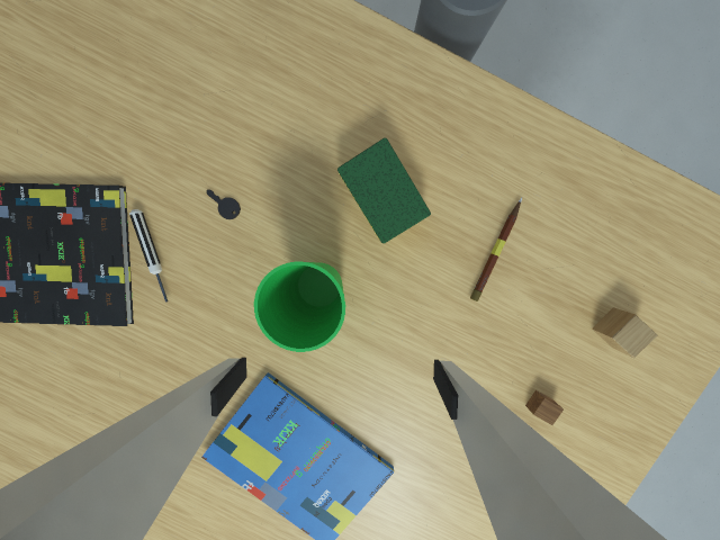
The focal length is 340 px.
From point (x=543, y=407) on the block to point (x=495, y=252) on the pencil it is 0.186 m.
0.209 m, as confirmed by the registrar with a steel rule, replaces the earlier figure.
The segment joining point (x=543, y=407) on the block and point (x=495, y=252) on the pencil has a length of 0.209 m.
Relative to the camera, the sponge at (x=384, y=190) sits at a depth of 0.384 m.
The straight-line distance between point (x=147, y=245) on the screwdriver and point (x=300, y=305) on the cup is 0.211 m.
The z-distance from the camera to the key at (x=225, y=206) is 0.432 m.
